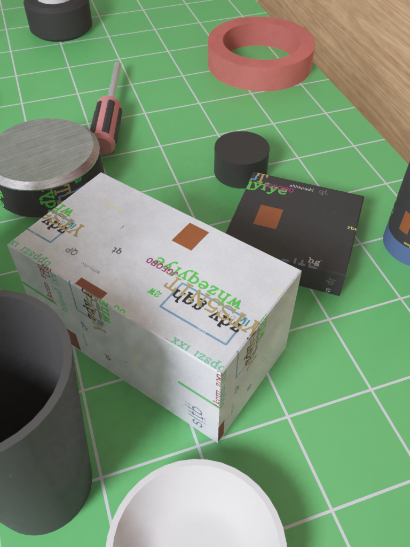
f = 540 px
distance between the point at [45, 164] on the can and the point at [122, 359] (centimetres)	17
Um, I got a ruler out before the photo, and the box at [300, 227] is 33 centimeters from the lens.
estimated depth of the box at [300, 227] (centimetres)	33
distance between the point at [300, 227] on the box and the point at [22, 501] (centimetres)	21.6
